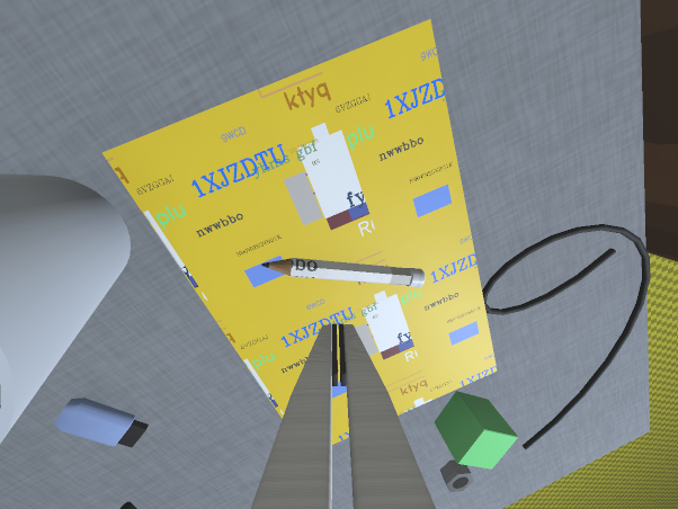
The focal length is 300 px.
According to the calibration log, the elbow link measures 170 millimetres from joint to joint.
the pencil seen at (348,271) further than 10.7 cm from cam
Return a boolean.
True
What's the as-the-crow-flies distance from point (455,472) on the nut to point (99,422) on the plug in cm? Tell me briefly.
Somewhere around 30 cm.
